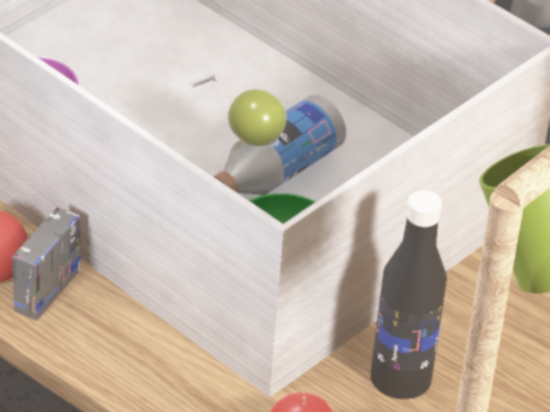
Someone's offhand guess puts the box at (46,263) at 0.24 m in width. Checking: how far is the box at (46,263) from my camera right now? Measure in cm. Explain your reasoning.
Physical size ≈ 10.1 cm
Edge pixels: (13, 301), (79, 225)
Size in pixels = √((79 - 13)² + (301 - 225)²) = 101 px
Focal length ≈ 2410 px
Depth = focal length · physical size / size in pixels = 2410 · 10.1 / 101 = 241.0 cm
